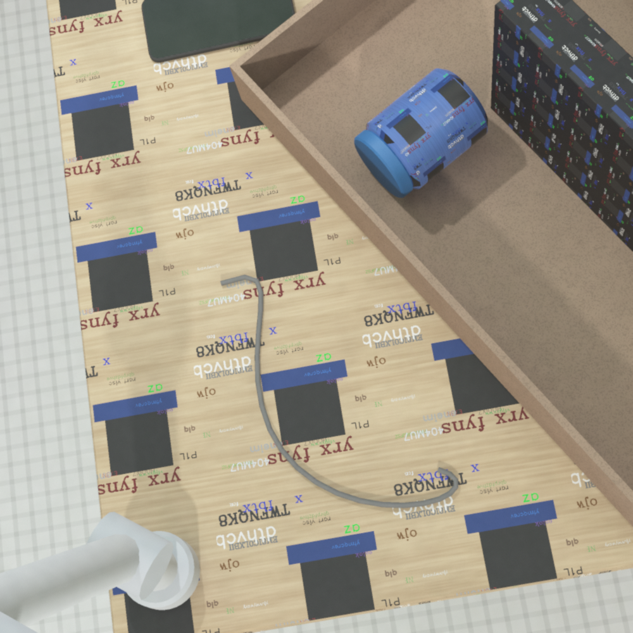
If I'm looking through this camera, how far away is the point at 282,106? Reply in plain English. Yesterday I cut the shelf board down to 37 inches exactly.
The depth of the point at 282,106 is 53.1 inches.
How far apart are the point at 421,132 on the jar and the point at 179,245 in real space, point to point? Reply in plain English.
The vector from the point at 421,132 on the jar to the point at 179,245 has a length of 10.7 inches.
